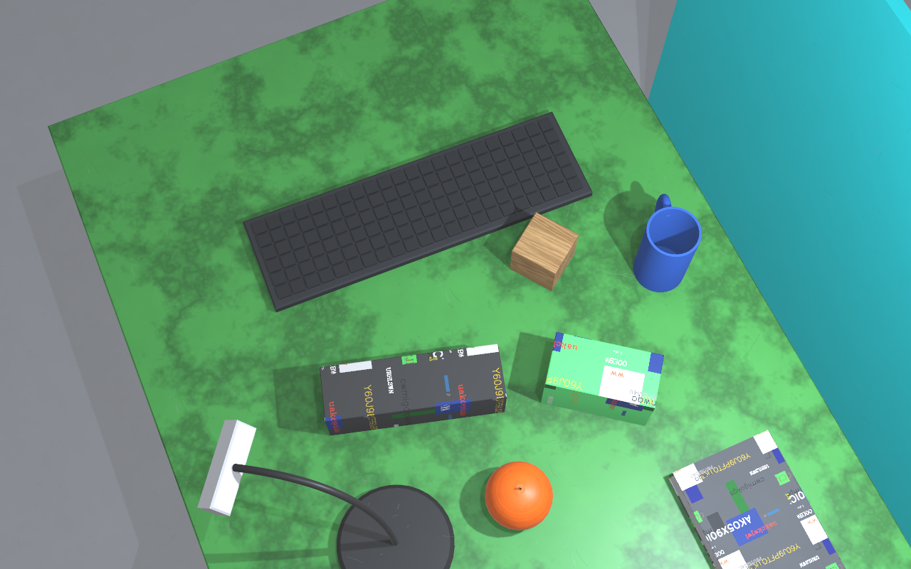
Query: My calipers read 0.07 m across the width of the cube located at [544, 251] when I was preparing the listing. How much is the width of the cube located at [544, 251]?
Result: 0.07 m
